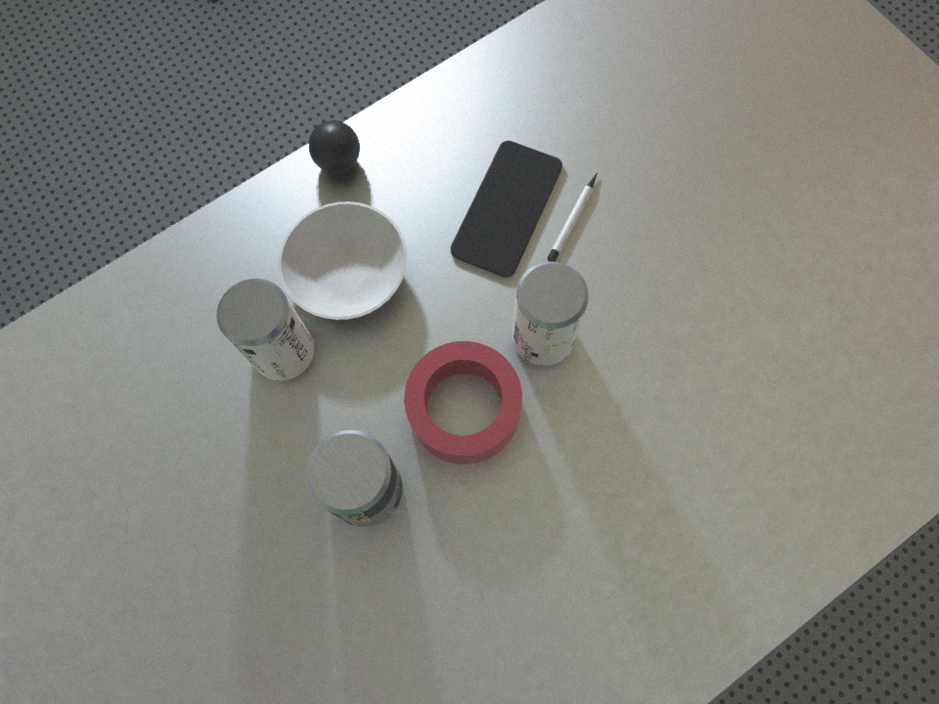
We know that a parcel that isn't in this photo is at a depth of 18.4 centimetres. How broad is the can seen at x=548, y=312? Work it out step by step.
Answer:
Depth: about 71.4 cm
Opposite edges: (516, 302), (580, 324)
Size in pixels = sqrt((580 - 516)^2 + (324 - 302)^2) = 68 px
Focal length: about 790 px
True size = depth * size in pixels / focal length = 71.4 * 68 / 790 = 6.1 cm
